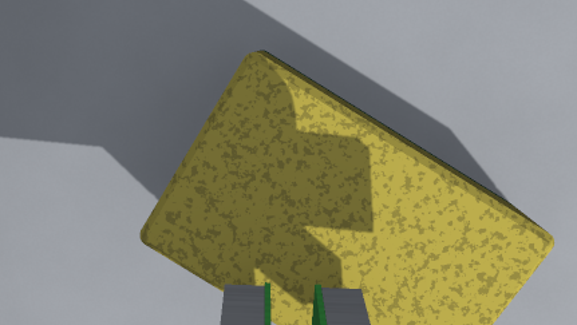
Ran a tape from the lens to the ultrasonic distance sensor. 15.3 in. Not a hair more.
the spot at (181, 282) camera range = 7.3 in
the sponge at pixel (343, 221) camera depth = 5.7 in
